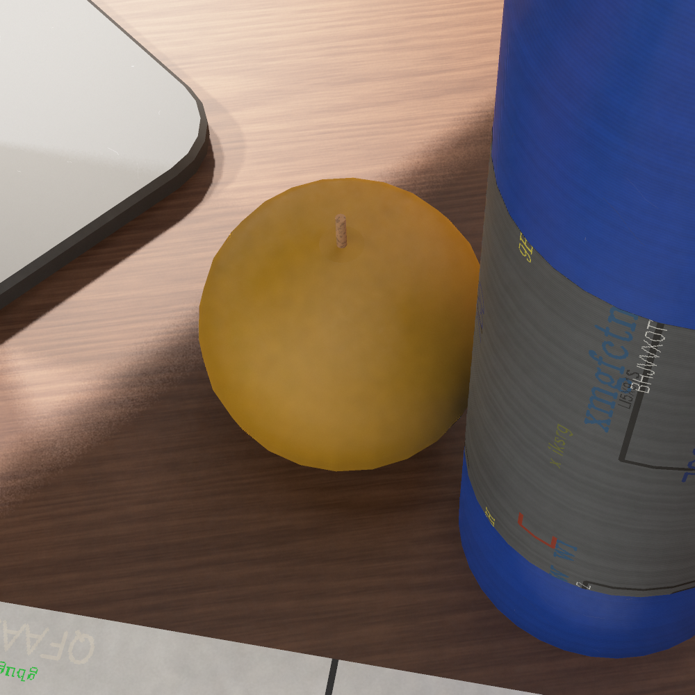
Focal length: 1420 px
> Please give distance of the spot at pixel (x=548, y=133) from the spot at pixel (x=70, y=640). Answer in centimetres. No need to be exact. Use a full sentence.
In the real scene, the spot at pixel (x=548, y=133) and the spot at pixel (x=70, y=640) are separated by 21 centimeters, point to point.
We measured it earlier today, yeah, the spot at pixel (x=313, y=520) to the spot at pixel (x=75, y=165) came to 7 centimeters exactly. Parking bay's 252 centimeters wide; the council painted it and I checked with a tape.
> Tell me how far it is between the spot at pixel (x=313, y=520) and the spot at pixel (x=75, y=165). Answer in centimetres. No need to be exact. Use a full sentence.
The straight-line distance between the spot at pixel (x=313, y=520) and the spot at pixel (x=75, y=165) is 7 centimeters.
